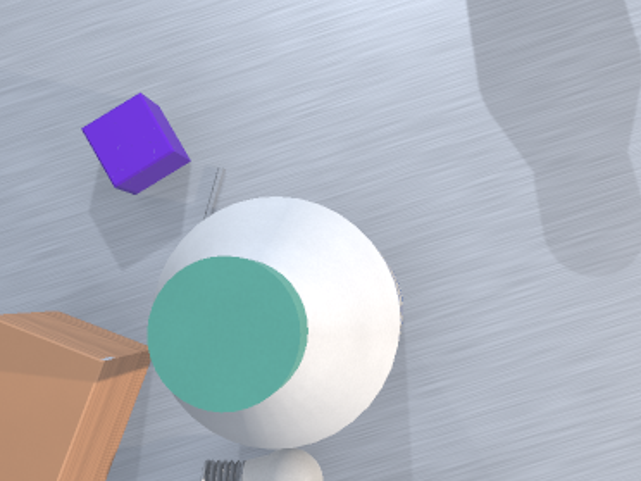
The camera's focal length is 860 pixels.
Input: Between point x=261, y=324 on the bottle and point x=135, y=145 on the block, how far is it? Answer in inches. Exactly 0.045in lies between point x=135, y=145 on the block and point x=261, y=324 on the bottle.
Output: 0.045in can't be right. It looks like about 8in.
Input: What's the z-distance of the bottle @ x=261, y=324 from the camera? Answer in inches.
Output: 7in.
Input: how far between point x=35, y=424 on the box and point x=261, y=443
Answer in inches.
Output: 5in.
